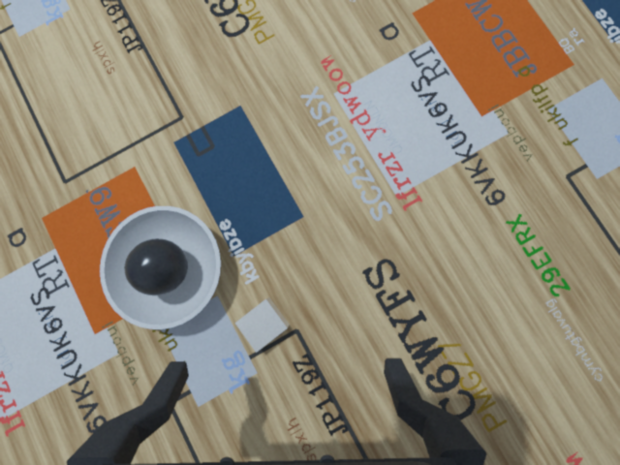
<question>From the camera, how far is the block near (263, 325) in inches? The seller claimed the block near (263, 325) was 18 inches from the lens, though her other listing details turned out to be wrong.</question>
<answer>8.5</answer>
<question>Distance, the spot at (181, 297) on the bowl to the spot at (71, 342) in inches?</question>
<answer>3.7</answer>
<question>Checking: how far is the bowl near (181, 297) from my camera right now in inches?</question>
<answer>9.1</answer>
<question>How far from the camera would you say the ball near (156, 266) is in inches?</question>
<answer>7.7</answer>
